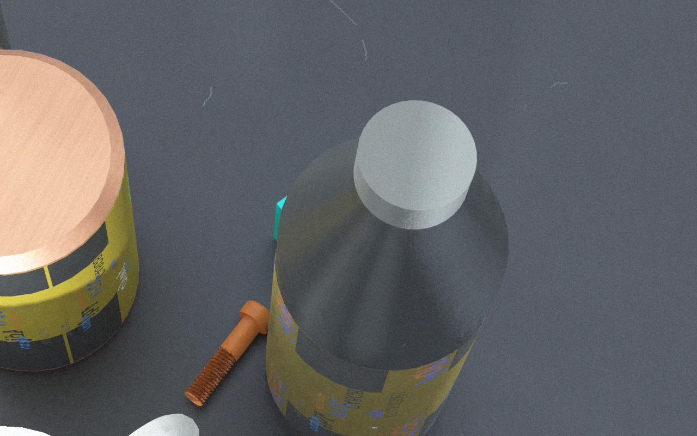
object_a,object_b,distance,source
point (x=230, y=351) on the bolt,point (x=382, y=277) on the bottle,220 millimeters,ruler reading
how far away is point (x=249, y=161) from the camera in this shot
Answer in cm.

about 87.6 centimeters

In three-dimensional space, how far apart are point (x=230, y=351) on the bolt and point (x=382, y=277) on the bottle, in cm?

22 centimeters

